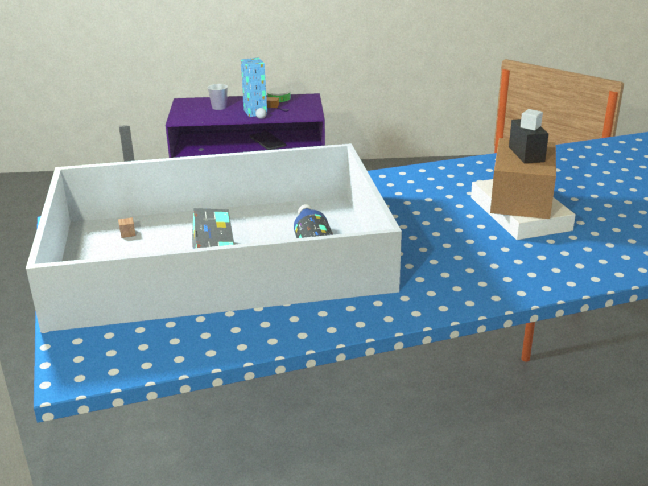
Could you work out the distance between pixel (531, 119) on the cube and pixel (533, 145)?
~0.05 m
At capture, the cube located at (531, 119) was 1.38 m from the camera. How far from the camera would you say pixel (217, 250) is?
~1.16 m
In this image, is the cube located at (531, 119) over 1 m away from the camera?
yes
